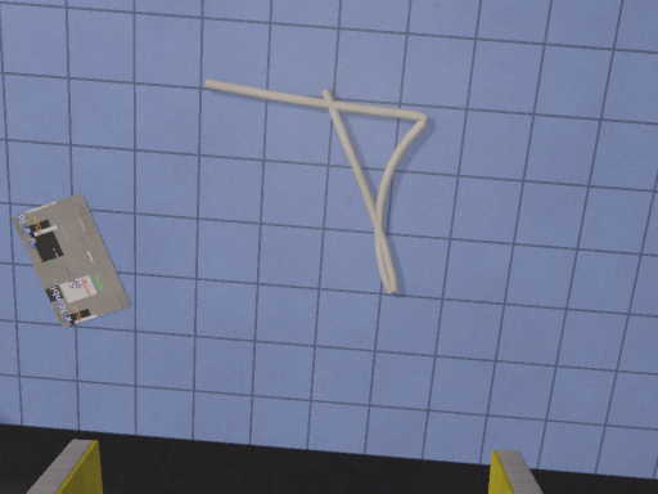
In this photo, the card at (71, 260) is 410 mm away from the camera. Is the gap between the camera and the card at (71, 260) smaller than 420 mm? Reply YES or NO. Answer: YES
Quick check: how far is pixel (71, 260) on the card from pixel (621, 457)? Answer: About 402 mm
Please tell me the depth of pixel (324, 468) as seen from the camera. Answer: About 898 mm
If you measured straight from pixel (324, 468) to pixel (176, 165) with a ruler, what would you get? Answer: About 636 mm
